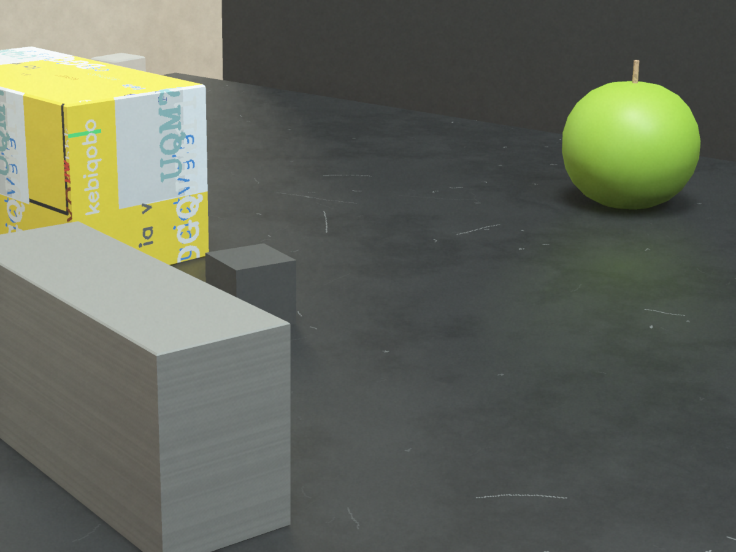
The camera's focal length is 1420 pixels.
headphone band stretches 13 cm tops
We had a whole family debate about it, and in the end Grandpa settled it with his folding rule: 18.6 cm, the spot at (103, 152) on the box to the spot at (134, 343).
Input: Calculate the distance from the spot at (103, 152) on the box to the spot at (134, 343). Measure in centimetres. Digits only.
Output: 18.6
